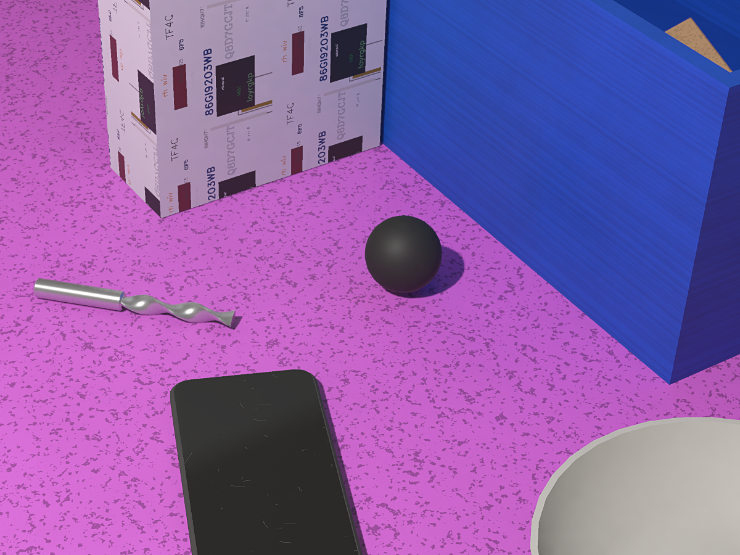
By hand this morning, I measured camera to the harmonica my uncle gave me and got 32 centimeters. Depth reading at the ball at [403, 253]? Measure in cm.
79.6 cm
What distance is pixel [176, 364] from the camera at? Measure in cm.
76.9 cm
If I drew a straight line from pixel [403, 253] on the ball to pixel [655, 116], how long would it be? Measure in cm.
15.4 cm
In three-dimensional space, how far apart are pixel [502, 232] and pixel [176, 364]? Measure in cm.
20.5 cm
